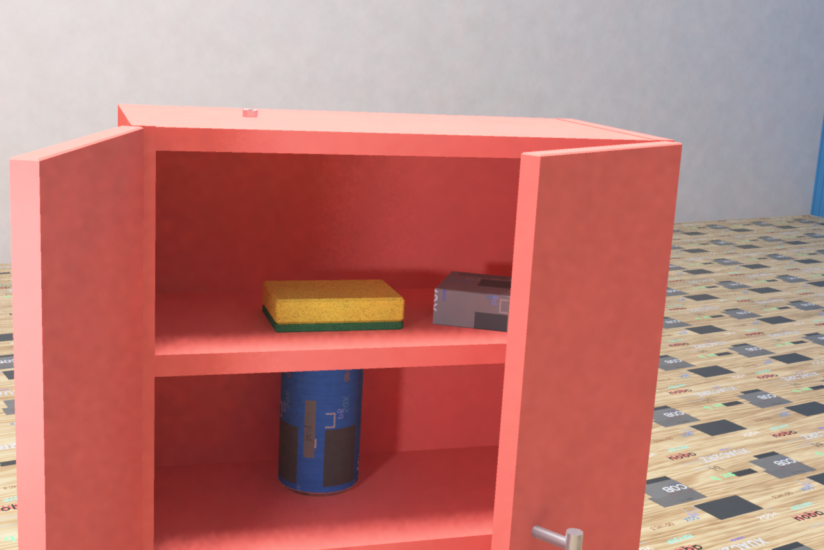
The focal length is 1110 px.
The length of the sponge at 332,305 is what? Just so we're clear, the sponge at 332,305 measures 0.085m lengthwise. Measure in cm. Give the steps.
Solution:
Real size ~ 8.5 cm (from the question)
So the length is 8.5 cm.
